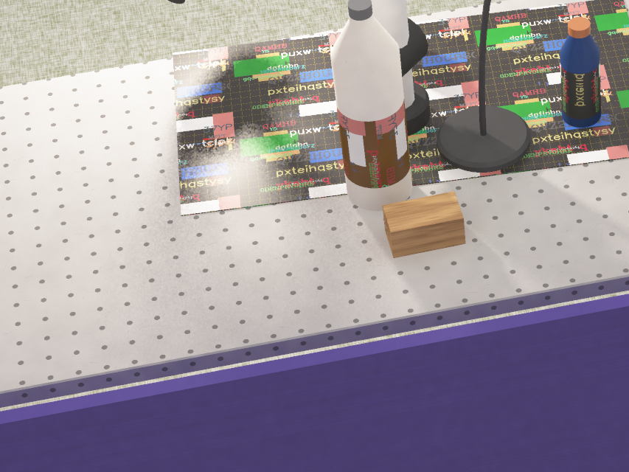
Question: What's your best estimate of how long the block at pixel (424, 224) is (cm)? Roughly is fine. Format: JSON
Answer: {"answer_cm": 10}

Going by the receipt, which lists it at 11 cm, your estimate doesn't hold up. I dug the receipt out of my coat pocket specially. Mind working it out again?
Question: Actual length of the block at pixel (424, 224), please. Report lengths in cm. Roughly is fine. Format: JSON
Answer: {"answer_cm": 11}

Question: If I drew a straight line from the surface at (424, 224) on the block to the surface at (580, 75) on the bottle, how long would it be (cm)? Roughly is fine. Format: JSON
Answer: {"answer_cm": 34}

